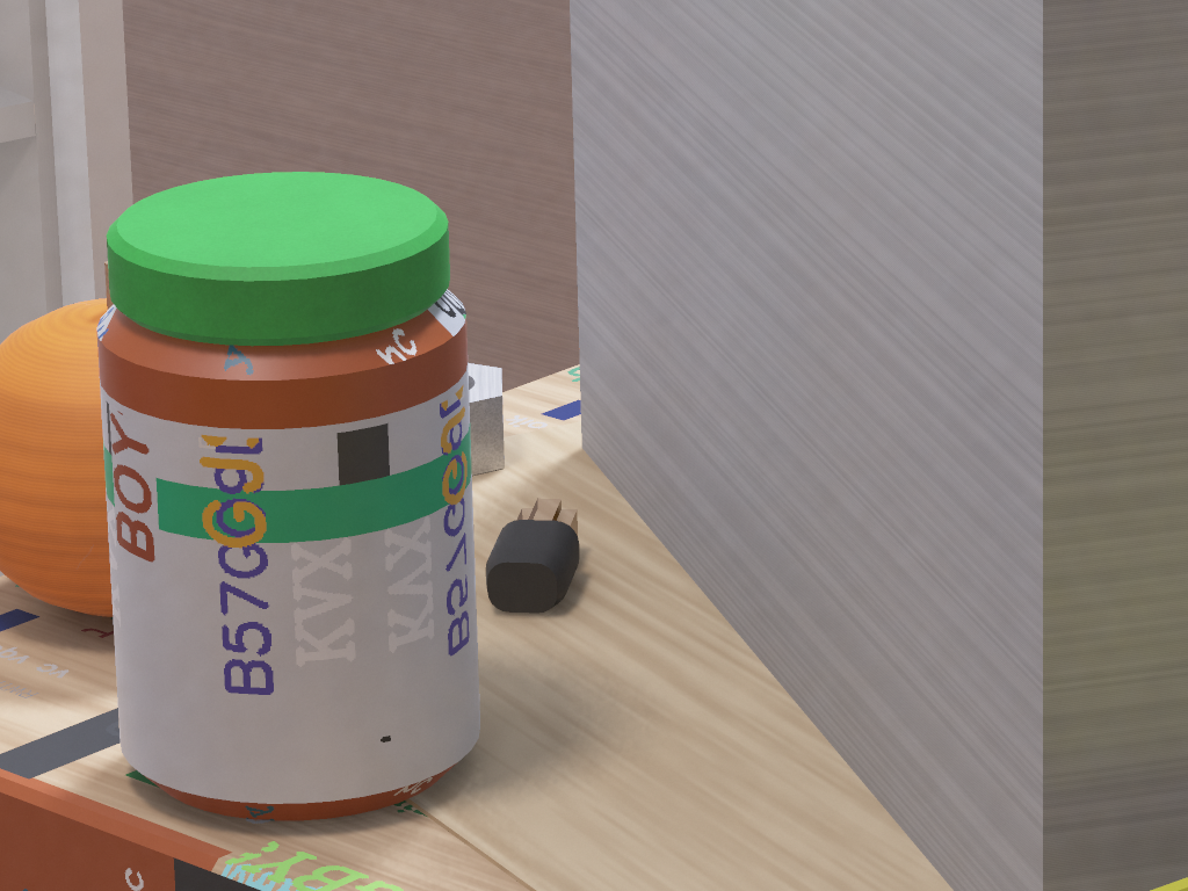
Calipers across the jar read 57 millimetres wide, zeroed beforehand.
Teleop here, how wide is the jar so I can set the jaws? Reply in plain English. Based on your figure, 57 millimetres.
